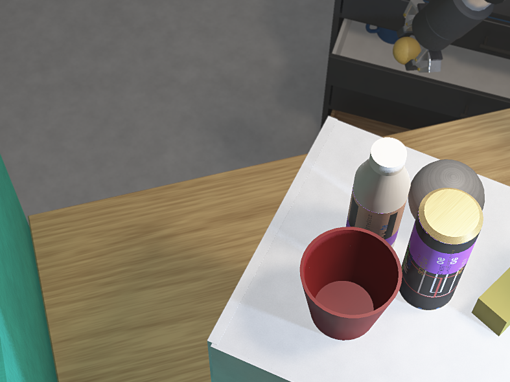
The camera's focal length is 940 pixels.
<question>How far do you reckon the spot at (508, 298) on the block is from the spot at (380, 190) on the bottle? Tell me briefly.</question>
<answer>Close to 15.8 cm.</answer>
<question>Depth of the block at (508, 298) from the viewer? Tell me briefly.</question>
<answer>Close to 83.9 cm.</answer>
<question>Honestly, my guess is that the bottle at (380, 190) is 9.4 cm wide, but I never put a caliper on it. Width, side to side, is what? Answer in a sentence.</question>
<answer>I'd say 4.7 cm.</answer>
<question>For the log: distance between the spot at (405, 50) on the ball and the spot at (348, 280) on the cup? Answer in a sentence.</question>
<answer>I get 63.5 cm.</answer>
